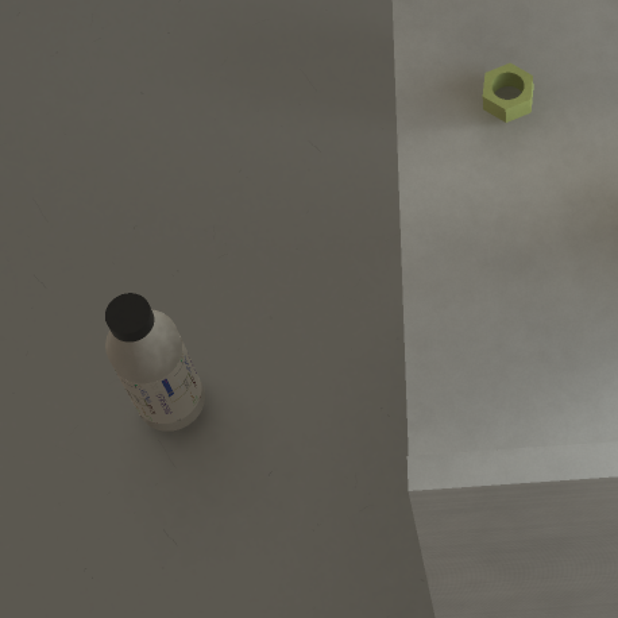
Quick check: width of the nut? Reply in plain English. About 1.9 cm.
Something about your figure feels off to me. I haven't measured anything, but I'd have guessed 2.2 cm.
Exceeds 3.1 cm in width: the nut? No
